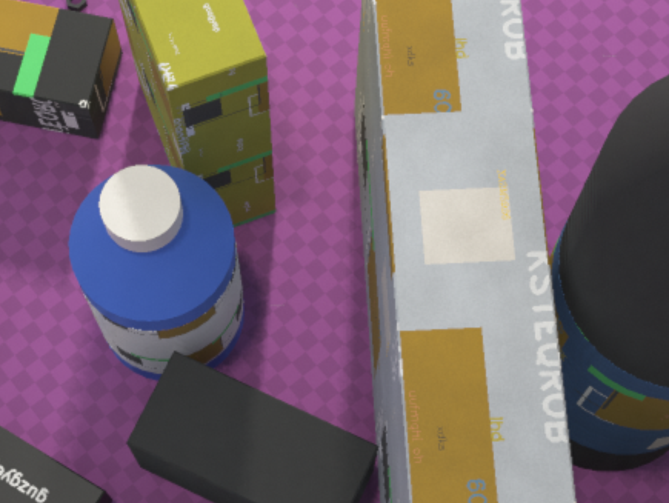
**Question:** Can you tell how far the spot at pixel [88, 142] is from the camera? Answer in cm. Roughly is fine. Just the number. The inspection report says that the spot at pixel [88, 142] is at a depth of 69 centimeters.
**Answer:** 69

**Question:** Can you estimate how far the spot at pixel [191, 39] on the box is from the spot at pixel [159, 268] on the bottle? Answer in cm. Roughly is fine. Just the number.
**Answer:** 9

